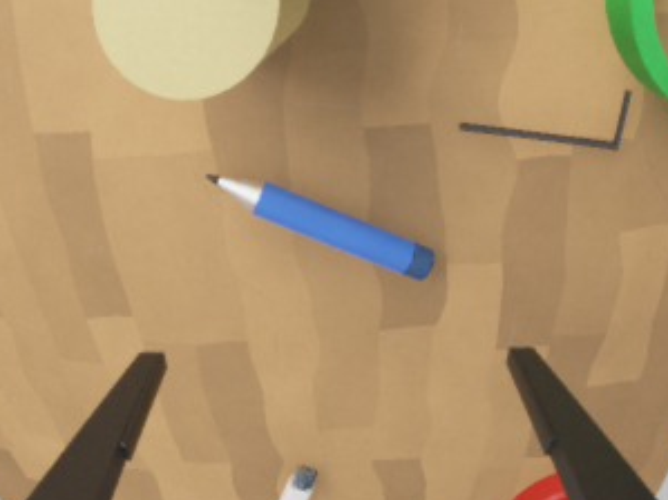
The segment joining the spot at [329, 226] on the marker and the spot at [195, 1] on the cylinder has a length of 120 millimetres.
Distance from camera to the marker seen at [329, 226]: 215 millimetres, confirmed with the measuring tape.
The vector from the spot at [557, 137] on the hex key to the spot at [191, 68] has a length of 150 millimetres.
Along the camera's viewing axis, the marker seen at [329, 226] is 215 millimetres out.
